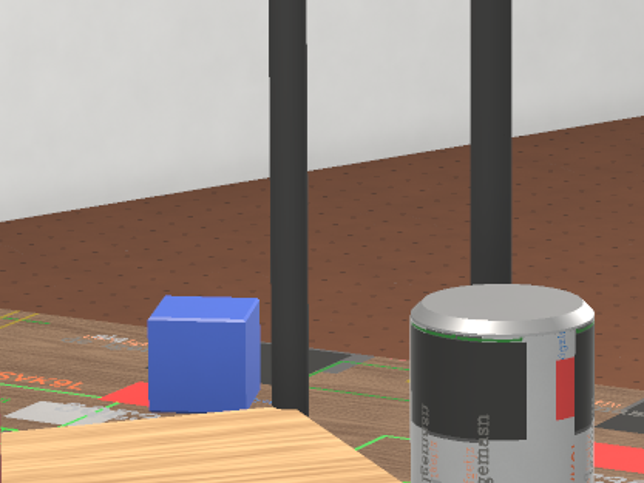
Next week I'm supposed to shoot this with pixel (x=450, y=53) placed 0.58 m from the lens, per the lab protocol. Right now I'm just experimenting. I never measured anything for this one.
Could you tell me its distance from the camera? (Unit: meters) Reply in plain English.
Maybe 5.86 m.
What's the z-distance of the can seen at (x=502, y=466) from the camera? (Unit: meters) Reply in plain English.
Maybe 1.98 m.
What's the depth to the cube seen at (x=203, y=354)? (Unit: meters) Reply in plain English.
About 2.34 m from the camera.
